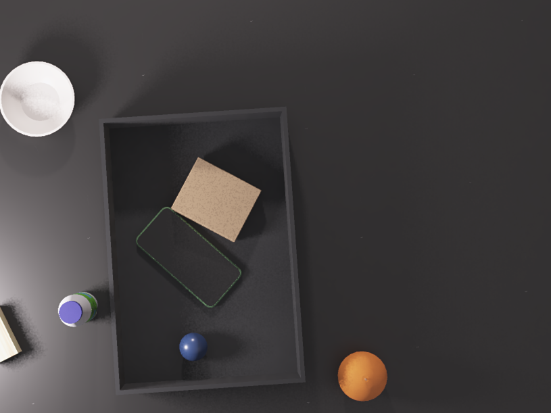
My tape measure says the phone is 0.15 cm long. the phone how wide 0.07 m
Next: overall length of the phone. It looks closer to 0.15 m, so I'd double-check that 0.15 cm.
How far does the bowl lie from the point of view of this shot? 1.58 m
